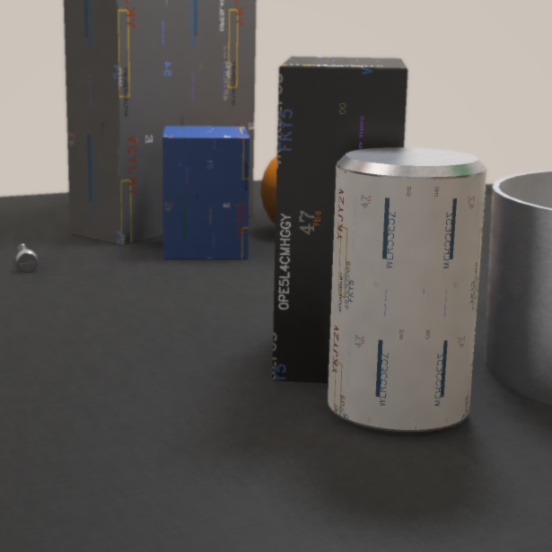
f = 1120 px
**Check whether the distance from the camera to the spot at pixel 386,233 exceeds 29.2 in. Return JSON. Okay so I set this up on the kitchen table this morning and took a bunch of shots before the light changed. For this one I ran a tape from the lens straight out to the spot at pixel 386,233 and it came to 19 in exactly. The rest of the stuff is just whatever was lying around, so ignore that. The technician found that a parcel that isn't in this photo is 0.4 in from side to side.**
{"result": false}

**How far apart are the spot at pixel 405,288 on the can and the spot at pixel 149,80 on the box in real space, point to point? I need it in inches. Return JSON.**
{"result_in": 17.4}

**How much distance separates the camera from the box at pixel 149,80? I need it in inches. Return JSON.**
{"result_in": 34.3}

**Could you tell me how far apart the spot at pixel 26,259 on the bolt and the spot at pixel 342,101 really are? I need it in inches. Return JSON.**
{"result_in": 12.9}

